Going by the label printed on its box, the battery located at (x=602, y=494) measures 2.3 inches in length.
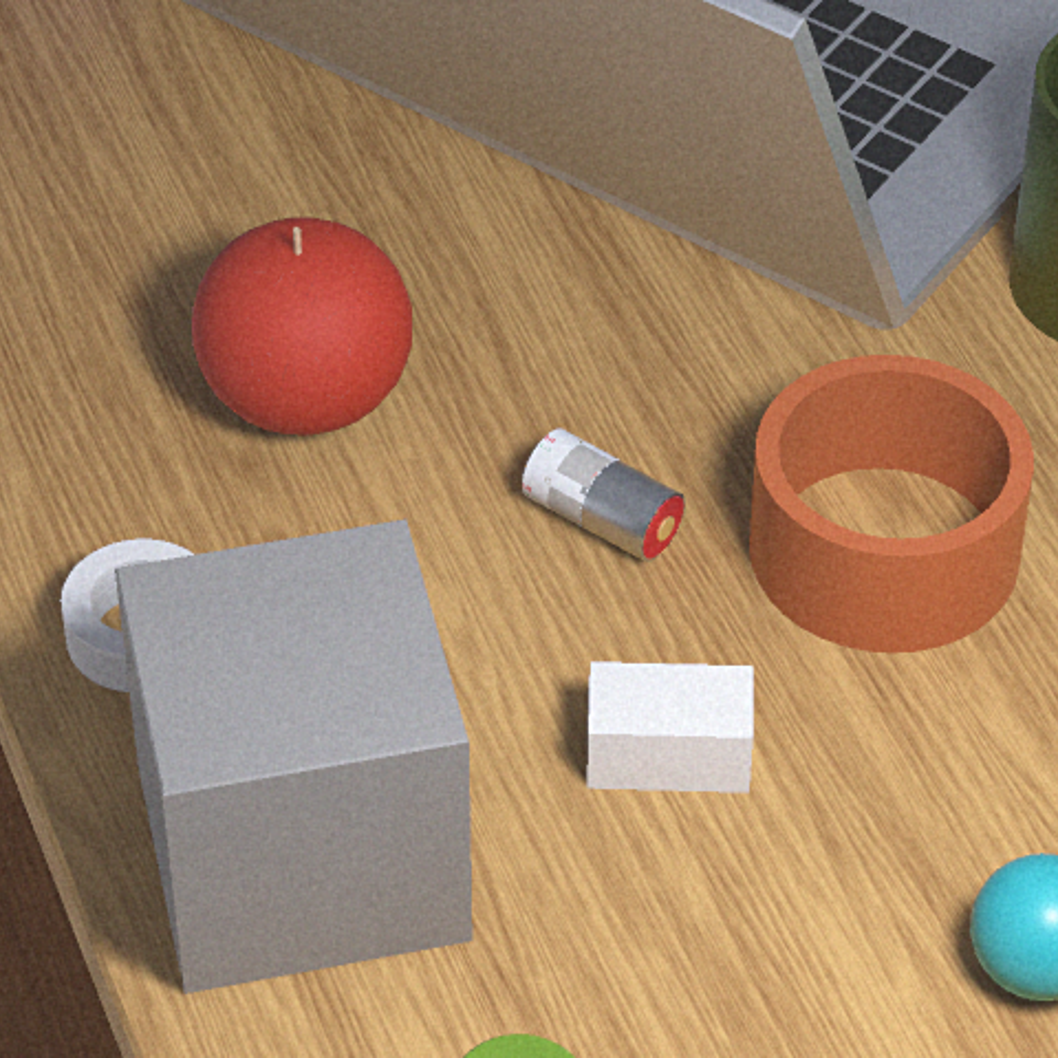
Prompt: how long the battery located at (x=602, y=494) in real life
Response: From what you told me, 2.3 inches.

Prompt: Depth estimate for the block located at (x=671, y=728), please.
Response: It's 50.2 inches away.

